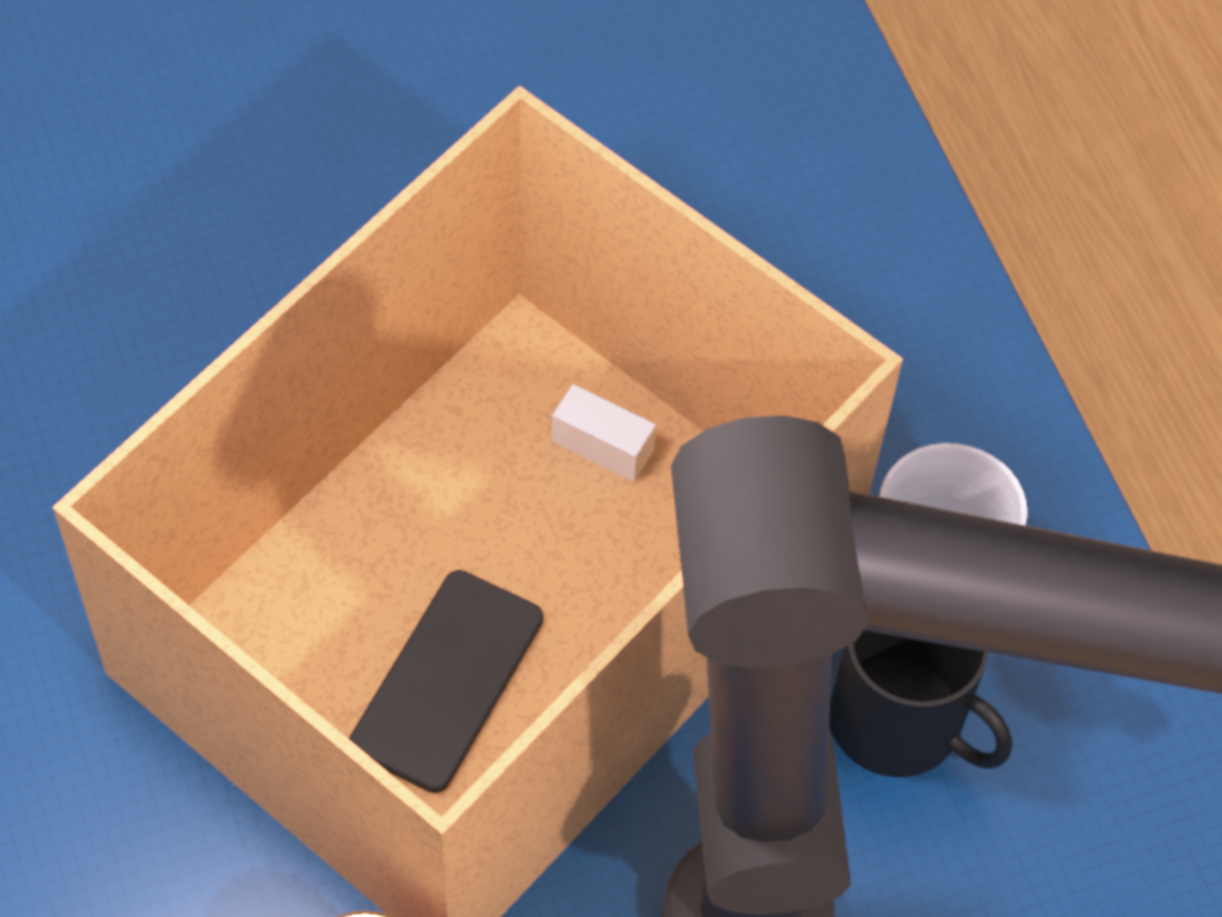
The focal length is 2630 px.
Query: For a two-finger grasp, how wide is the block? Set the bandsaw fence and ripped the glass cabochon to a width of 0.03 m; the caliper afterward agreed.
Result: The block: about 0.04 m.
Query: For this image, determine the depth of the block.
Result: I'd estimate 1.73 m.
